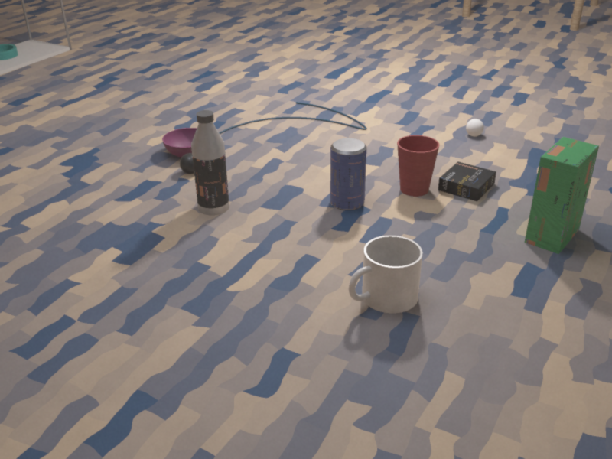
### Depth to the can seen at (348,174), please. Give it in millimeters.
1222 millimeters

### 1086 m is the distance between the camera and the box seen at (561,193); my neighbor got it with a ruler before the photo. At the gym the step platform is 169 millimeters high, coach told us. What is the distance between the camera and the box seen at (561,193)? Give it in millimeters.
Roughly 1086 millimeters. The 1086 m figure must have the wrong number or unit.

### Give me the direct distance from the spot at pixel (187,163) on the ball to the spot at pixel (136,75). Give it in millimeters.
687 millimeters

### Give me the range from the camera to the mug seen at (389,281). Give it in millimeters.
976 millimeters

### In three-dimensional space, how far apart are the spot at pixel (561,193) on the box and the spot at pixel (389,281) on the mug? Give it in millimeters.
337 millimeters

